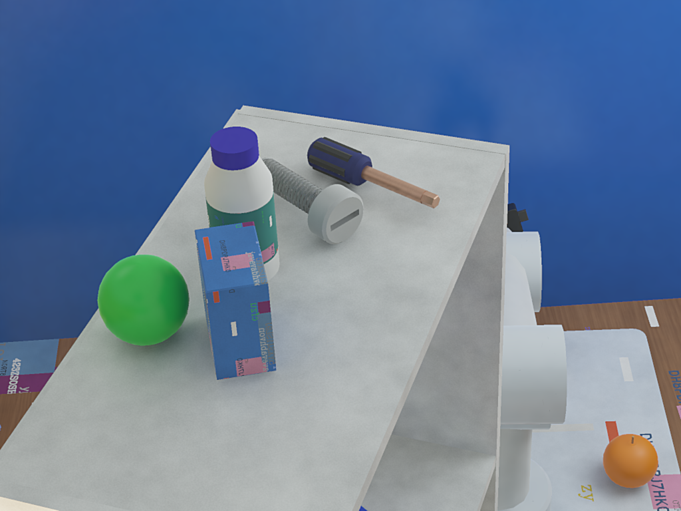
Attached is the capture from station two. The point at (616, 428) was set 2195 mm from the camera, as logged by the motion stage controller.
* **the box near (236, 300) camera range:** 1102 mm
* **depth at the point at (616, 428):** 2195 mm
